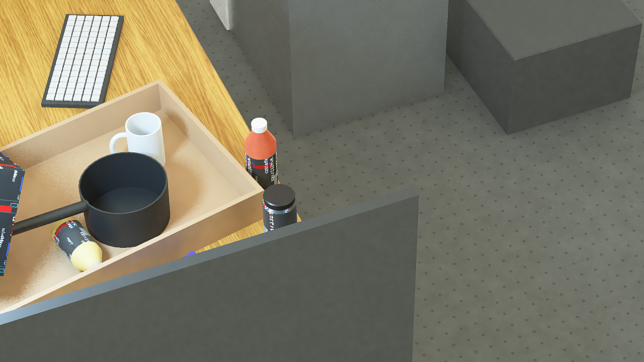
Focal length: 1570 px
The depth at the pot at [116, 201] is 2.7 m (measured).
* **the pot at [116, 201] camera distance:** 2.7 m
